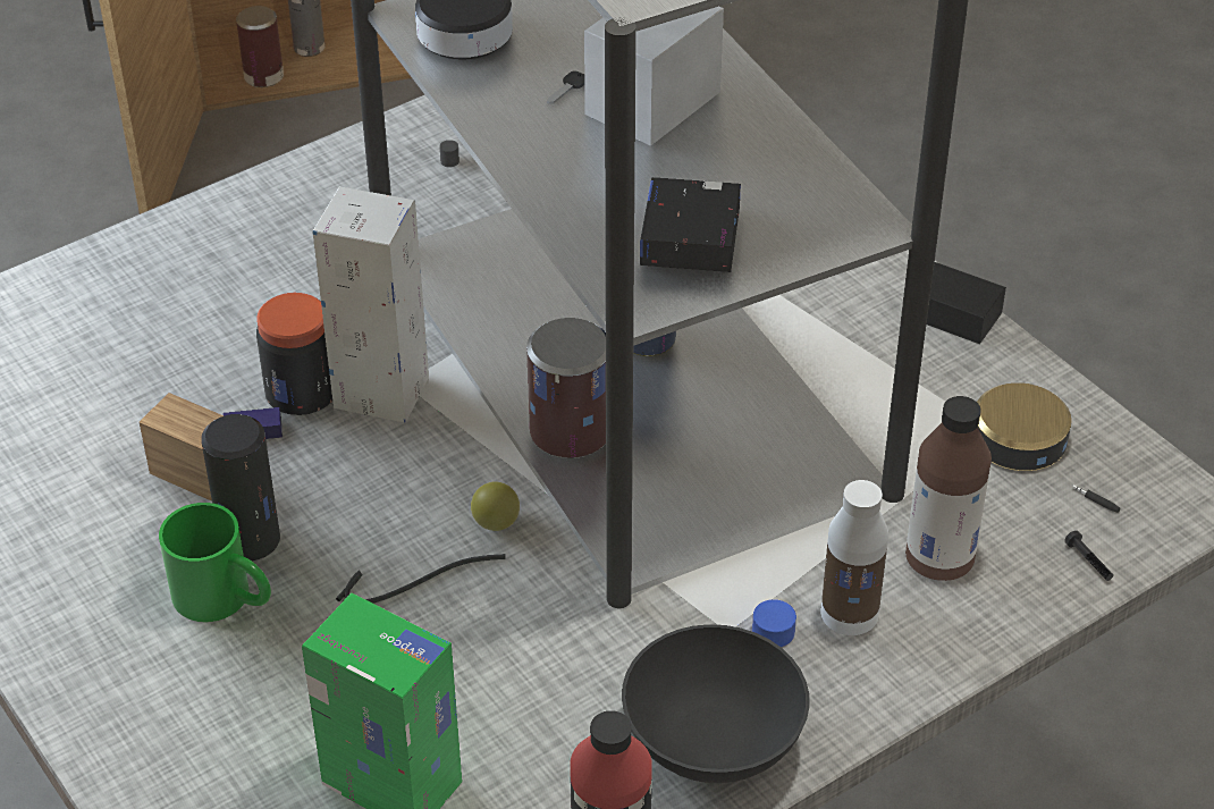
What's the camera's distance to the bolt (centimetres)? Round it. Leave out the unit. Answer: 191
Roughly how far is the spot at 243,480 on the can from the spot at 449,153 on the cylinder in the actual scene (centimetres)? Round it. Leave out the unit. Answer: 58
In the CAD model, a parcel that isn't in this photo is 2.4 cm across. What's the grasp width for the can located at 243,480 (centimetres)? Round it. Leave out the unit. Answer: 5
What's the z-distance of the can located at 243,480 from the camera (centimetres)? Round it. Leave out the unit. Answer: 187
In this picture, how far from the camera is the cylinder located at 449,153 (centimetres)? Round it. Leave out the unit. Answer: 232
